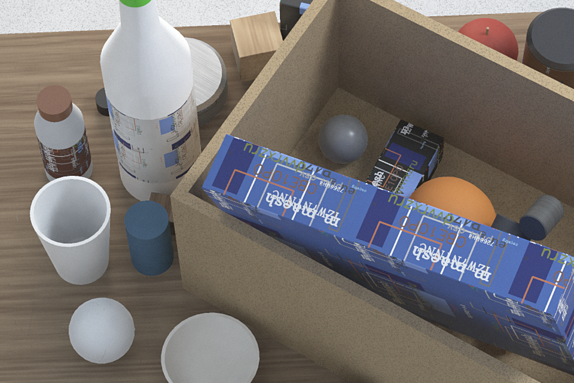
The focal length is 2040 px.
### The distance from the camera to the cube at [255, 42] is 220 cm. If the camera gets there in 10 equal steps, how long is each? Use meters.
0.22 metres

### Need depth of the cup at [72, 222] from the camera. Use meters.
2.12 metres

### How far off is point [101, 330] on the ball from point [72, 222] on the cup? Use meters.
0.15 metres

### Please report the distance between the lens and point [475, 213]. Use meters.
2.05 metres

